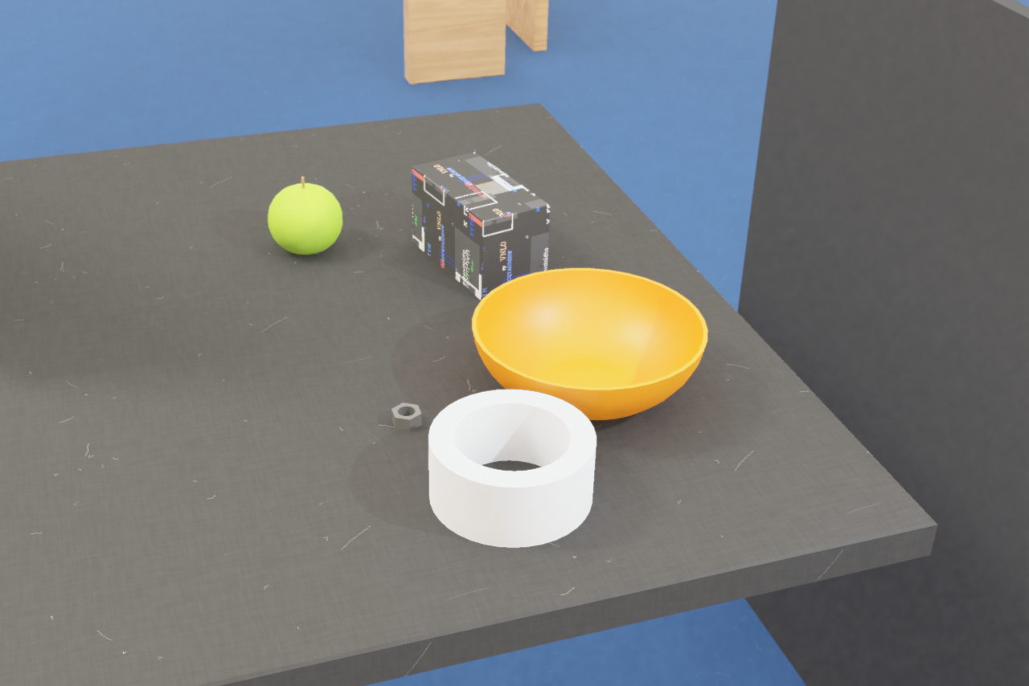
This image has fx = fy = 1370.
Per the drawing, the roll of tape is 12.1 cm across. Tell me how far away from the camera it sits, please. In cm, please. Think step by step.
Actual size = 12.1 cm (from the question)
Endpoints: (429, 468), (593, 468)
Apparent size = 593 - 429 = 164 px
Distance = focal length * actual size / apparent size = 1370 * 12.1 / 164 = 101.1 cm
